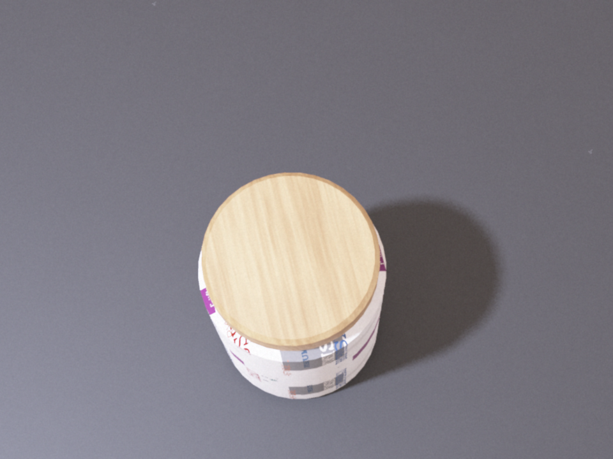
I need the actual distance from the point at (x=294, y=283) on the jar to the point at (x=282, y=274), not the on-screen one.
Roughly 0.005 m in a straight line.
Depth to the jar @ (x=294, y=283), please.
Its depth is about 0.456 m.
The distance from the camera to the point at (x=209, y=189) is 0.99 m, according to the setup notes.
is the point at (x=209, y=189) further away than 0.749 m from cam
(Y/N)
Y
